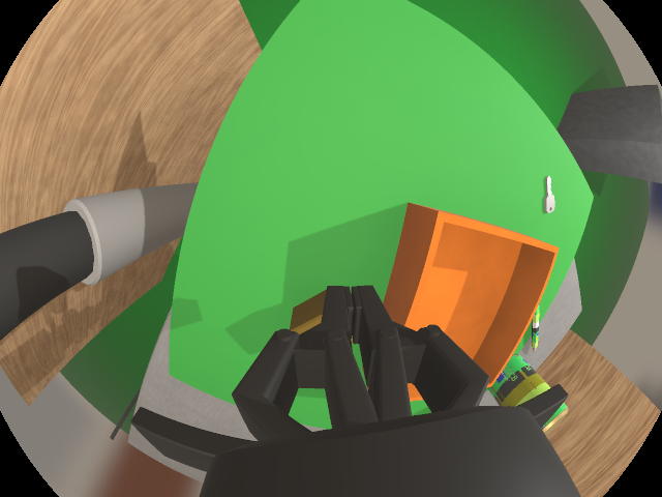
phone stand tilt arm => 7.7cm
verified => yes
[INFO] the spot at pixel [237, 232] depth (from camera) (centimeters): 15.4
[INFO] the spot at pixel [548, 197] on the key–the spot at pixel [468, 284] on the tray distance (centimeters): 13.4
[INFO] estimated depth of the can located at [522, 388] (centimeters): 16.5
